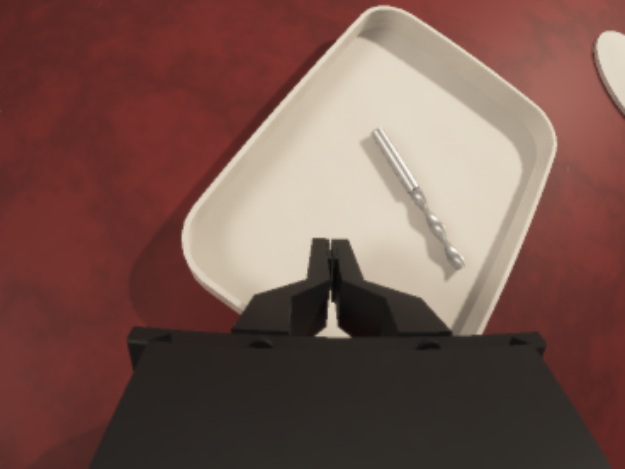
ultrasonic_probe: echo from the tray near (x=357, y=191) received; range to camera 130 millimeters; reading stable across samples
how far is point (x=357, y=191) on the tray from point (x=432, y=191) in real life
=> 25 millimeters
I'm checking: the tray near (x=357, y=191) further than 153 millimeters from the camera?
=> no
